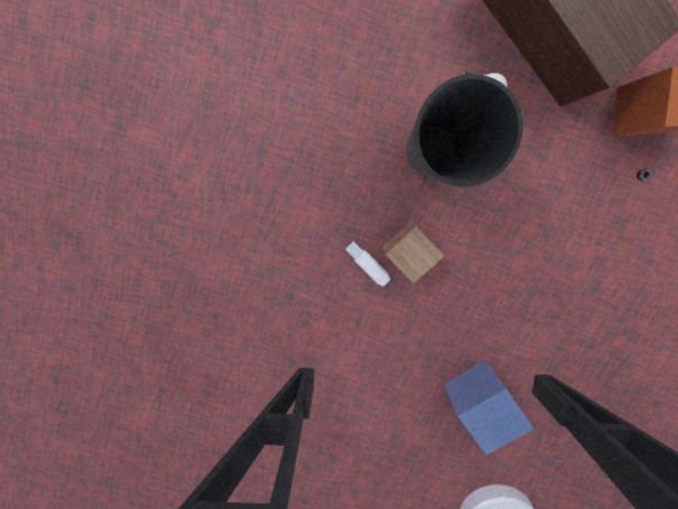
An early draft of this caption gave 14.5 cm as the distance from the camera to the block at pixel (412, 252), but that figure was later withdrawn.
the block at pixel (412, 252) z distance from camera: 31.5 cm
